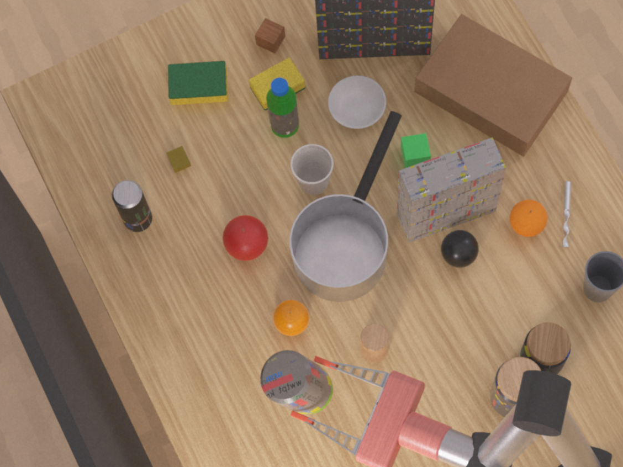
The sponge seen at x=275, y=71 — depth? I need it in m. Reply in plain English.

Relative to the camera, the sponge seen at x=275, y=71 sits at a depth of 2.69 meters.

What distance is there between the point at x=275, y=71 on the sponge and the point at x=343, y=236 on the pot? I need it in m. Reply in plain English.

Measured point to point, the point at x=275, y=71 on the sponge and the point at x=343, y=236 on the pot are 0.34 meters apart.

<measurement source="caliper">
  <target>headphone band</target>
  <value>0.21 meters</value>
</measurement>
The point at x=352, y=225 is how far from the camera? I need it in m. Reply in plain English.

The point at x=352, y=225 is at a depth of 2.61 meters.

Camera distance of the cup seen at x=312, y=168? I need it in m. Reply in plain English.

The cup seen at x=312, y=168 sits 2.65 meters from the camera.

